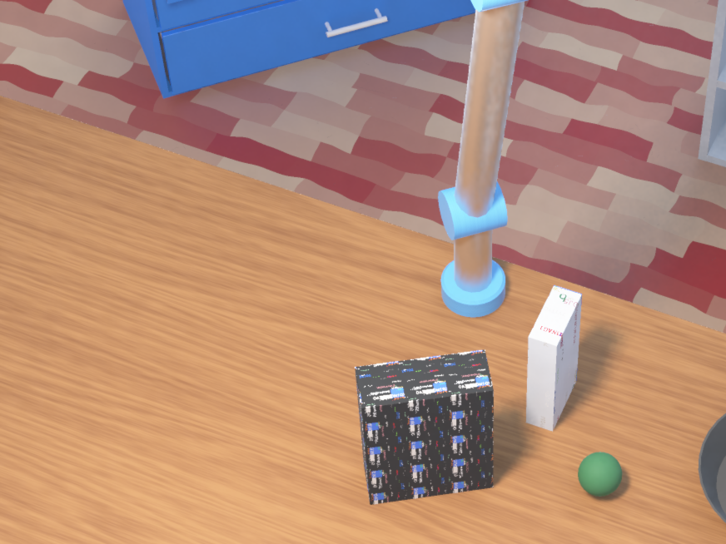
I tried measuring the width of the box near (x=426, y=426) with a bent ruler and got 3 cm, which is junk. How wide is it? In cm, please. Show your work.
Depth: about 234.0 cm
Edges: (361, 436), (492, 418)
Size in pixels = sqrt((492 - 361)^2 + (436 - 418)^2) = 132 px
Focal length: about 1920 px
Actual size = depth * size in pixels / focal length = 234.0 * 132 / 1920 = 16.1 cm
